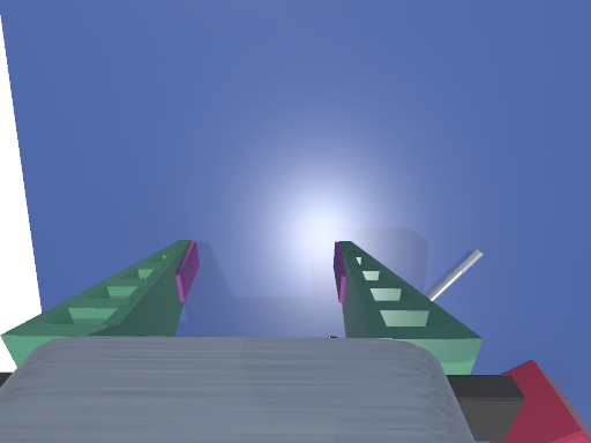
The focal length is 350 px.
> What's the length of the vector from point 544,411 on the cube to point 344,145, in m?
roughly 0.146 metres
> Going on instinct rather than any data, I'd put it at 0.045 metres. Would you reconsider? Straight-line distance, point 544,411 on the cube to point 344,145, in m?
roughly 0.146 metres
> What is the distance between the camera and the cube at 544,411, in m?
roughly 0.152 metres
